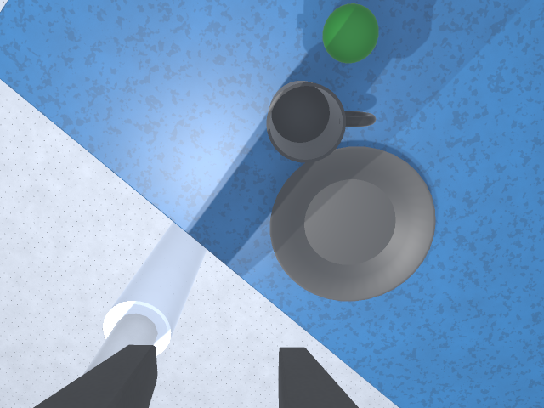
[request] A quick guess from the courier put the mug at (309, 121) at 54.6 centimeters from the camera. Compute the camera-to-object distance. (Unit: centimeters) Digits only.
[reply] 47.6
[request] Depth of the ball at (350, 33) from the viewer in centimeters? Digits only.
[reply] 39.8
